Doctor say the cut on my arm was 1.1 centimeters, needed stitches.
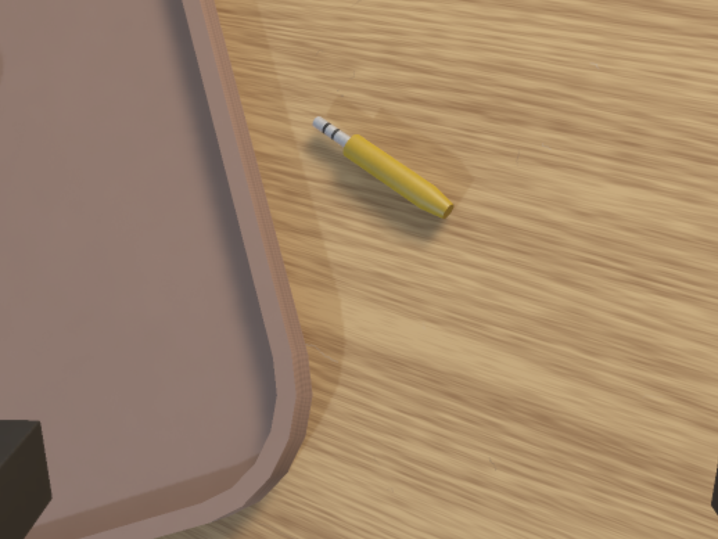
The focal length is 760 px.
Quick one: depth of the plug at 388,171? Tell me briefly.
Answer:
20.3 centimeters from the camera.
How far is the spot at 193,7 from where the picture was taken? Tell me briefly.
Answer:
23 centimeters or so.
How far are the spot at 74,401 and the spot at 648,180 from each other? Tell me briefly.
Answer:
Looks like 17.9 centimeters.
